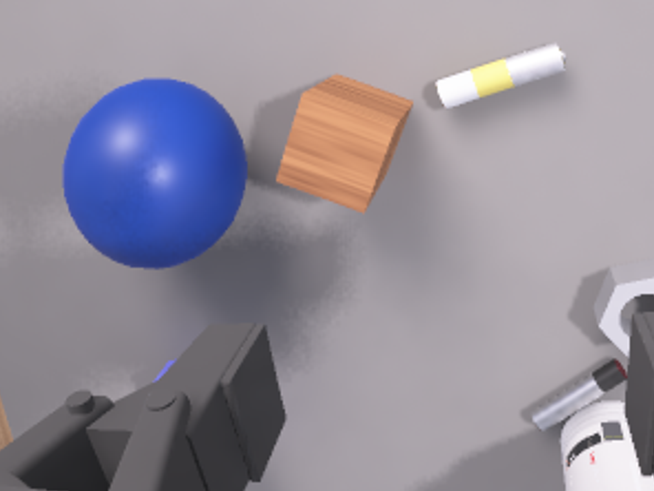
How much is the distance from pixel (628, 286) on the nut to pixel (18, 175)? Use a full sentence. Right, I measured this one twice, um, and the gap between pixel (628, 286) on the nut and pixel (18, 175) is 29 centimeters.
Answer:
Measured point to point, pixel (628, 286) on the nut and pixel (18, 175) are 29 centimeters apart.
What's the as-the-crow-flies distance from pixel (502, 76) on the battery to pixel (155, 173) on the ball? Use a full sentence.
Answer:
The Euclidean distance from pixel (502, 76) on the battery to pixel (155, 173) on the ball measures 12.7 centimeters.
